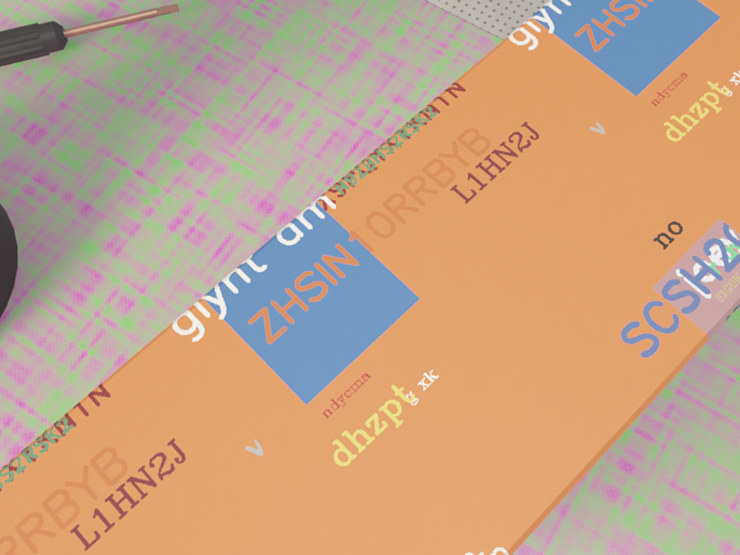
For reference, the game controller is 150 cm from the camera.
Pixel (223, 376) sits 12.2 cm from the camera.
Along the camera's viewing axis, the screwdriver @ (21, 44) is 38.9 cm out.
